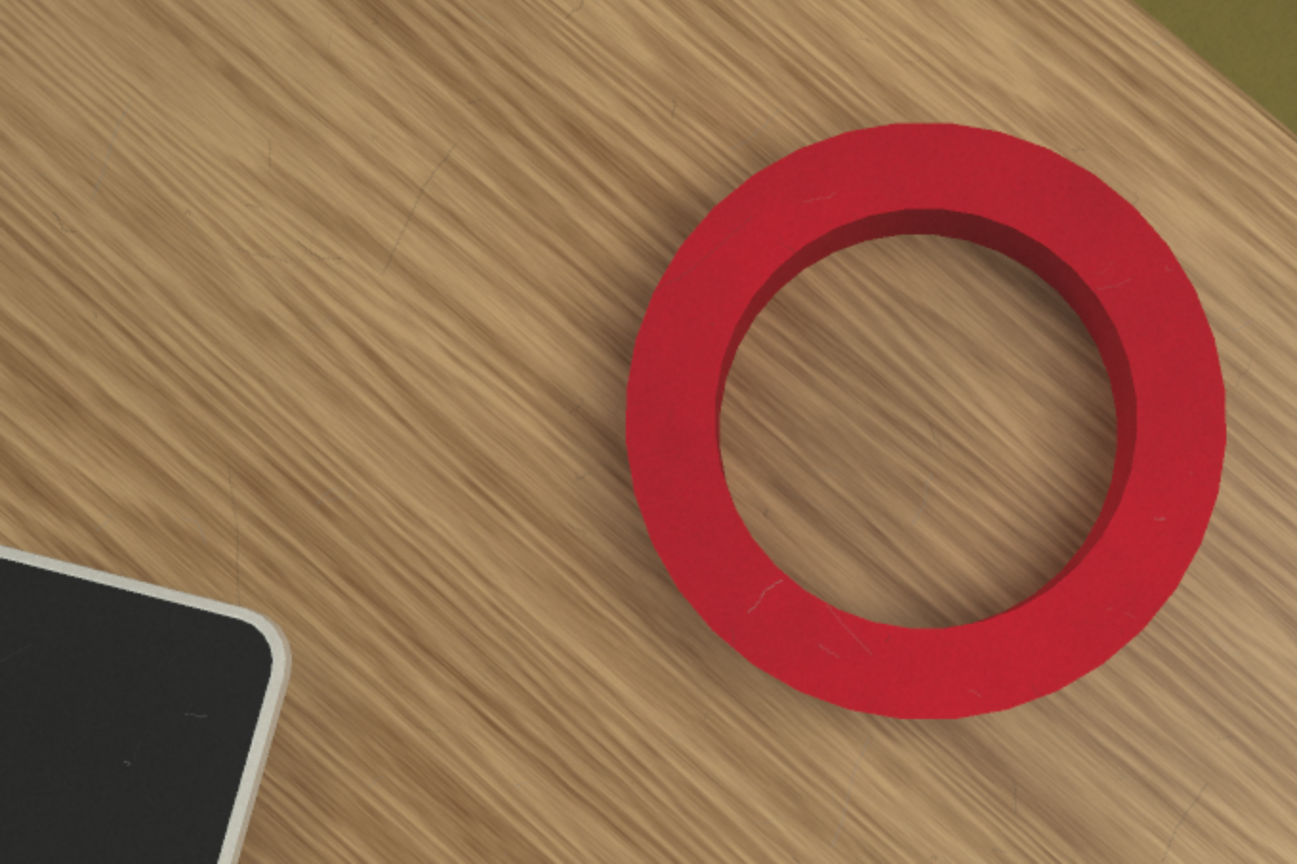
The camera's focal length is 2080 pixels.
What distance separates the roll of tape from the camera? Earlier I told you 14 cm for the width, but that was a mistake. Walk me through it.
Actual span ≈ 10.8 cm
Endpoints: (626, 420), (1225, 420)
Span in pixels = 1225 − 626 = 599 px
Depth = focal length × actual span ÷ span in pixels = 2080 × 10.8 ÷ 599 = 37.5 cm
